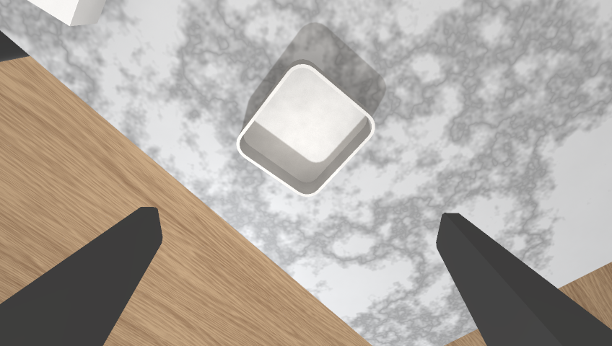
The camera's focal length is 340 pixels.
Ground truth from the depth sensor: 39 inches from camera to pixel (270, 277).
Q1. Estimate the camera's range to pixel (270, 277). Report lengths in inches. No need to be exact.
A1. 39 inches.

